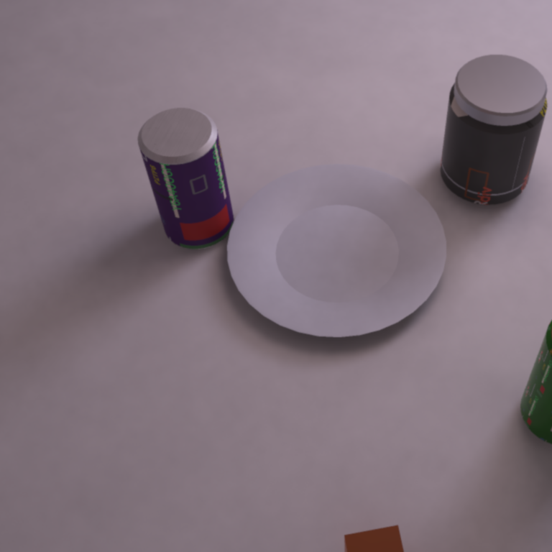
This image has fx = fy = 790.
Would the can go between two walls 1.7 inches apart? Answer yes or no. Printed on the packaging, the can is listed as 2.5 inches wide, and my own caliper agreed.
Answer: No
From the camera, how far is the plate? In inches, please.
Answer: 29.1 inches
